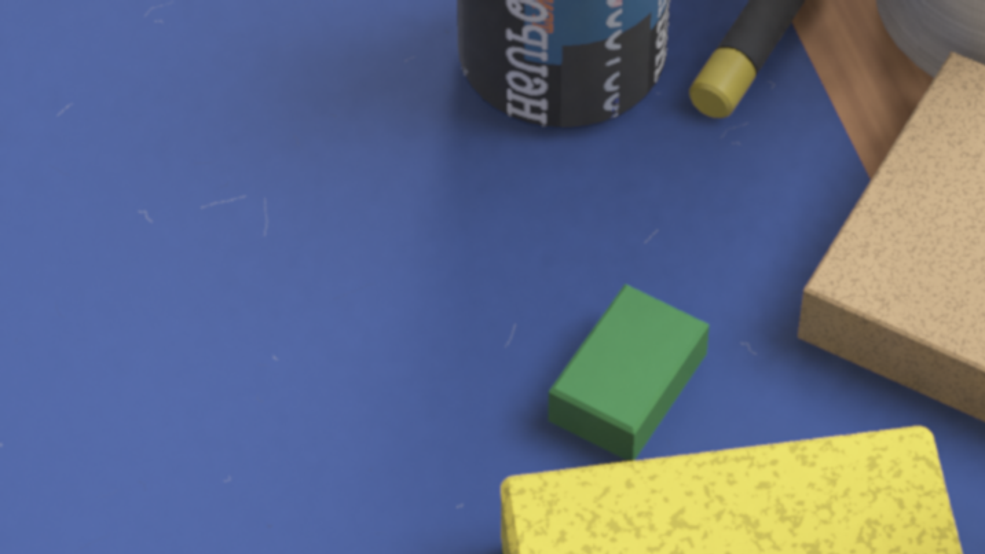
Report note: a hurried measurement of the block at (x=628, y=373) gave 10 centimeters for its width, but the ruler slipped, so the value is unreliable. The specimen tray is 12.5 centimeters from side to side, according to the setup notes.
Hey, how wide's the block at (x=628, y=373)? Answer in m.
0.026 m
